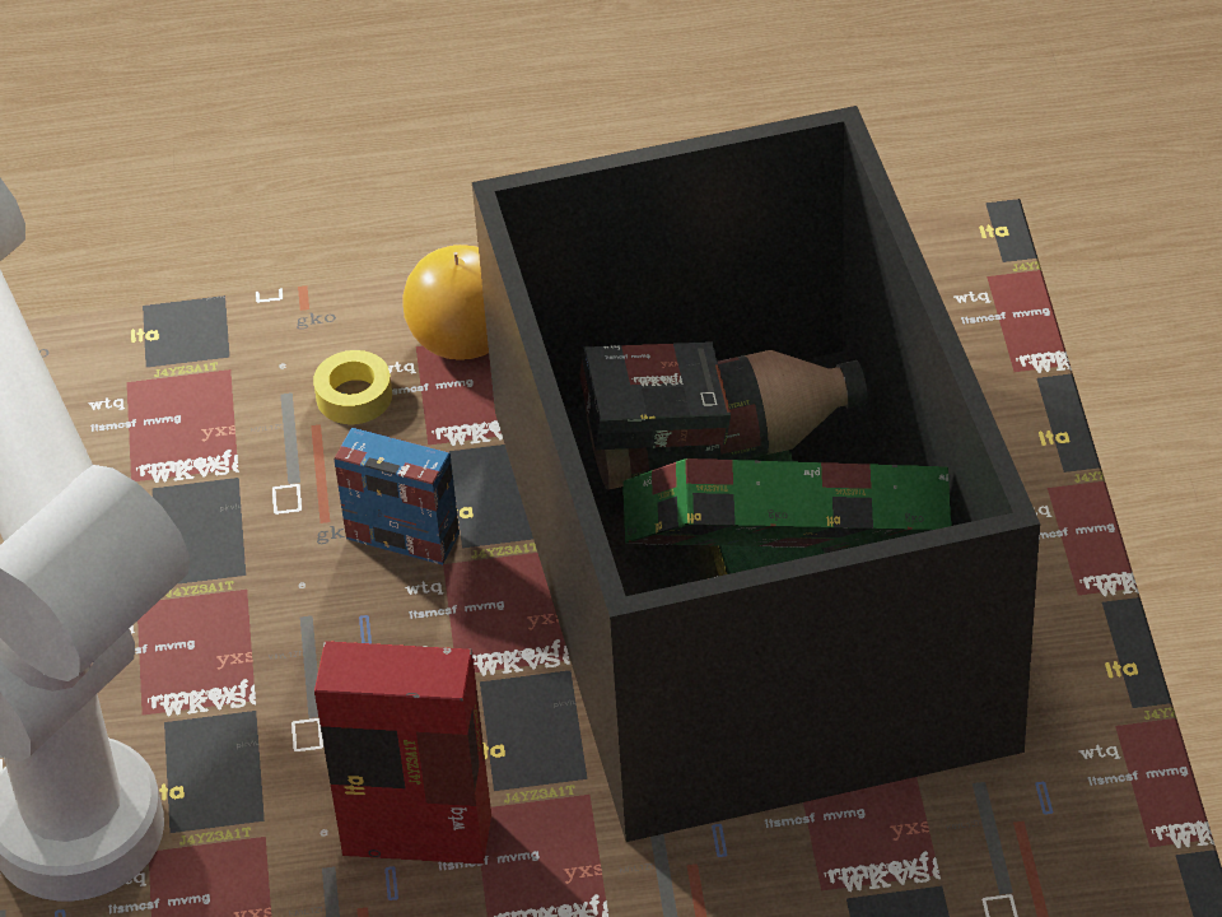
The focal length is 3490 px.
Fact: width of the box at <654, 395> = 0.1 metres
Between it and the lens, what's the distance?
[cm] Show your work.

Real span ≈ 10.0 cm (as stated)
Endpoints: (584, 398), (724, 392)
Apparent span = √((724 − 584)² + (398 − 392)²) = 140 px
Distance from the camera = focal length × real span ÷ apparent span = 3490 × 10.0 ÷ 140 = 249.3 cm
